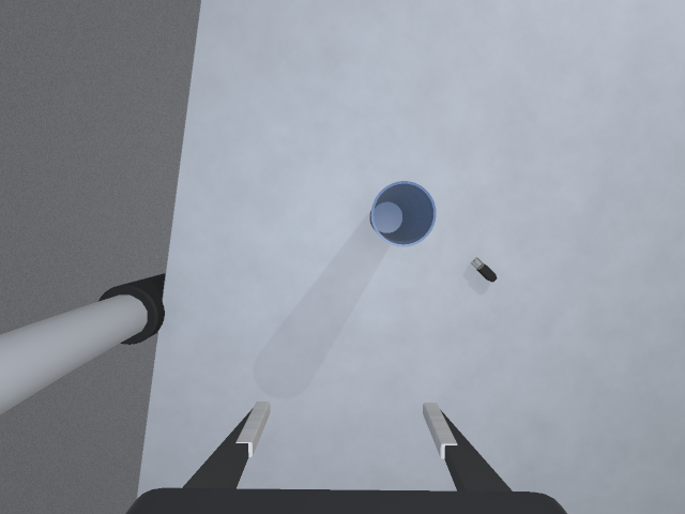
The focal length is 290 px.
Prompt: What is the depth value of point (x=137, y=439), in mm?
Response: 1373 millimetres.

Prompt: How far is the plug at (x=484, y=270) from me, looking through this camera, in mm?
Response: 442 millimetres.

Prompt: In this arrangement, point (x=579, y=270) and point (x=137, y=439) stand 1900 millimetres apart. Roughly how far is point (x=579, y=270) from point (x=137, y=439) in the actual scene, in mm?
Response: 1900 millimetres.

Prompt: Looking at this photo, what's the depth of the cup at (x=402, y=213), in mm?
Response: 456 millimetres.

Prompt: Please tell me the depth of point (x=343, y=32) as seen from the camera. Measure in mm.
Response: 435 millimetres.

